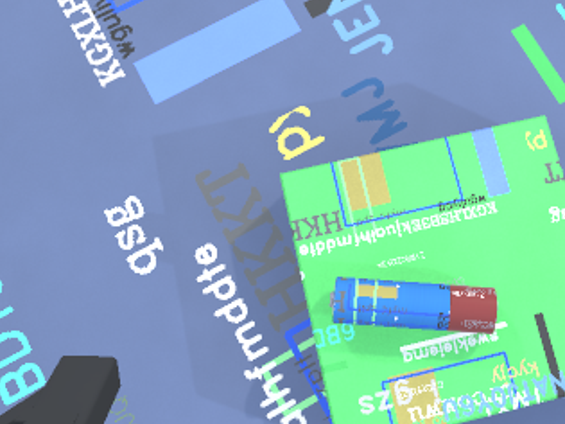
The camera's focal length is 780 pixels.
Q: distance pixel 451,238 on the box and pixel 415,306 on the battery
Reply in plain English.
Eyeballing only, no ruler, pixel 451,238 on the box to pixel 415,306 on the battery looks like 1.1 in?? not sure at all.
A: It's about 1.2 in.
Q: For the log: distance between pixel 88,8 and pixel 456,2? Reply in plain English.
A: Around 5.7 in, point to point.
